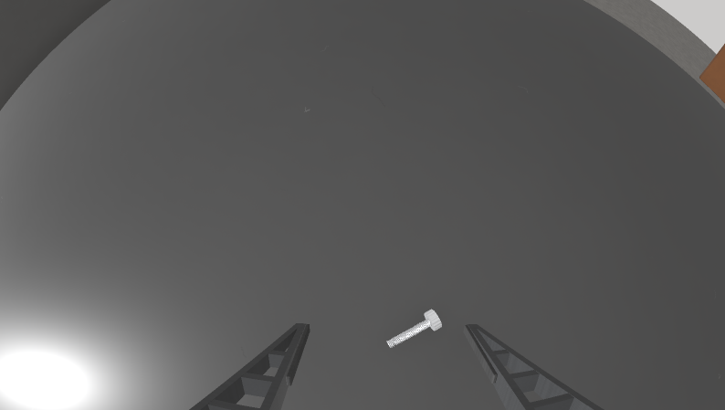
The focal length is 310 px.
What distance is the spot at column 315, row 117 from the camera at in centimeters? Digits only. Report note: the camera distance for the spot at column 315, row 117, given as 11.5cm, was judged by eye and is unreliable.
18.8
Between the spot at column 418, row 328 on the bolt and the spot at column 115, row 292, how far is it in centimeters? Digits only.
17.3
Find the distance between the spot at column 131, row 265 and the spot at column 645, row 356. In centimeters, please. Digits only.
31
